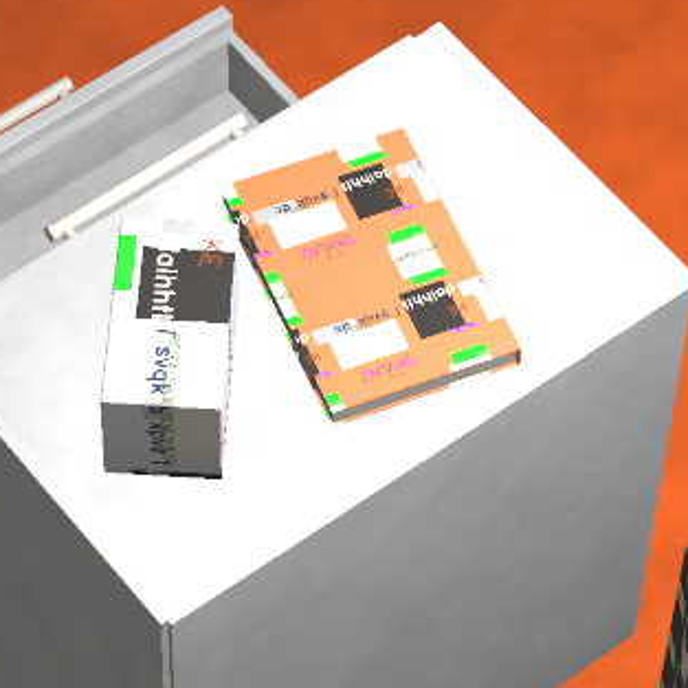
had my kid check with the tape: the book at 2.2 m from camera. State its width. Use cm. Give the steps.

Distance from the camera: about 220.0 cm (given)
Edge pixels: (280, 319), (458, 232)
Apparent span = sqrt((458 - 280)^2 + (319 - 232)^2) = 198 px
Focal length: about 3760 px
Actual span = distance from the camera * apparent span / focal length = 220.0 * 198 / 3760 = 11.6 cm
